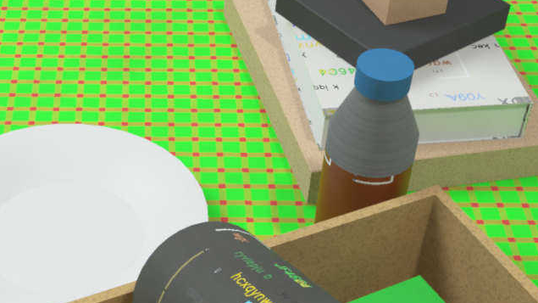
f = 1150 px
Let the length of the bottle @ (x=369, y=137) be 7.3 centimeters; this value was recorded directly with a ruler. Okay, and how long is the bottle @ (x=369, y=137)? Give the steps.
True span ≈ 7.3 cm, as given
There's nothing to calculate: the length is 7.3 cm.
